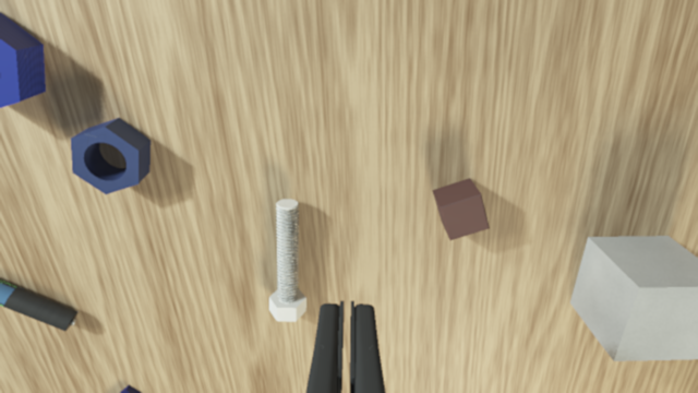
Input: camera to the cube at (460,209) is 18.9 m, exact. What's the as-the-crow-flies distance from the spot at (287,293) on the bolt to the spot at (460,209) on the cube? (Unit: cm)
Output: About 8.9 centimeters, straight-line.
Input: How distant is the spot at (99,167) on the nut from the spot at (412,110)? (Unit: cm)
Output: Straight line: 13.3 centimeters.
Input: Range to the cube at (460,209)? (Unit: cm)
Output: Roughly 18.9 centimeters. The 18.9 m figure must have the wrong number or unit.
